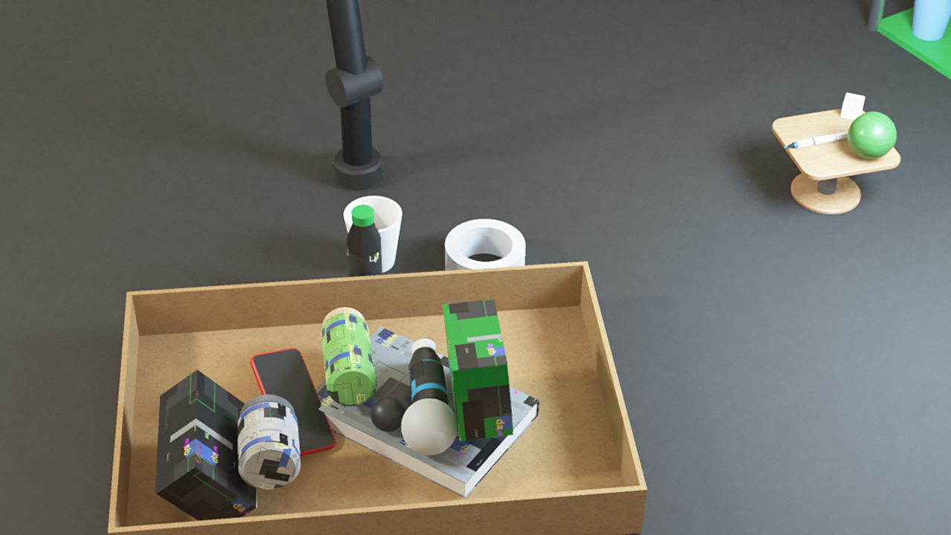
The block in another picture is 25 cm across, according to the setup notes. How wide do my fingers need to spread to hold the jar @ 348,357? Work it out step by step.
Distance ≈ 191.4 cm
Endpoints: (324, 359), (372, 353)
Size in pixels = sqrt((372 - 324)^2 + (359 - 353)^2) = 48 px
Focal length ≈ 1570 px
Actual size = distance * size in pixels / focal length = 191.4 * 48 / 1570 = 5.9 cm
